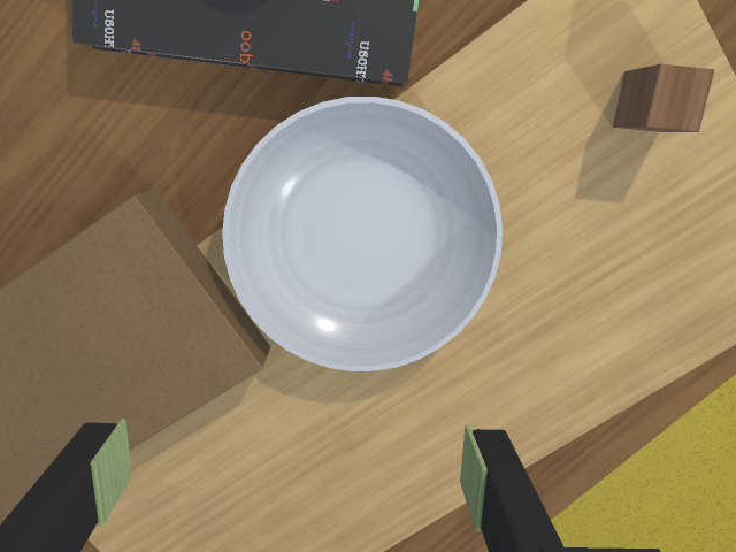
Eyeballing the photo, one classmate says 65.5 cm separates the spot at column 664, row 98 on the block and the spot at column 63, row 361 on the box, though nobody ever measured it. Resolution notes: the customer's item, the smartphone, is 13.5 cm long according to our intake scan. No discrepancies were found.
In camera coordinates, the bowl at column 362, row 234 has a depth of 32 cm.
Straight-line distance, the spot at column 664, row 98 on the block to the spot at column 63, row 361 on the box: 34.4 cm.
